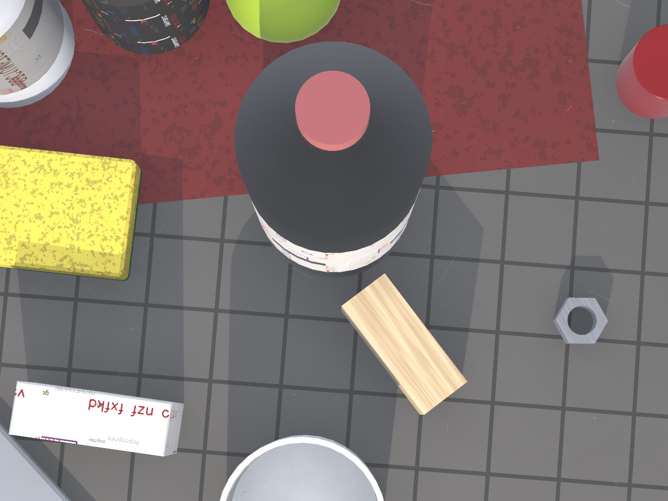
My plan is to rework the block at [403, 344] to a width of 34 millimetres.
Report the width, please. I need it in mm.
31
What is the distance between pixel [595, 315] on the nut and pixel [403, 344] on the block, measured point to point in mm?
117
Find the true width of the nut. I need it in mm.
31
